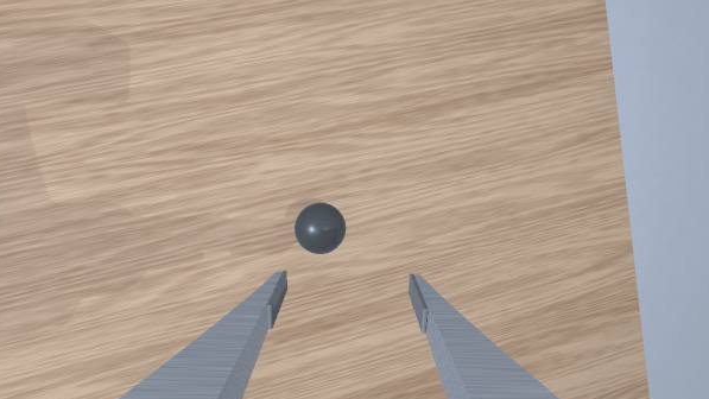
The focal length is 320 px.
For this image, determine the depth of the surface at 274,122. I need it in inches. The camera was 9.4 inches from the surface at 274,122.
9.4 inches
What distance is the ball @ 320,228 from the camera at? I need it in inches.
~8.5 inches
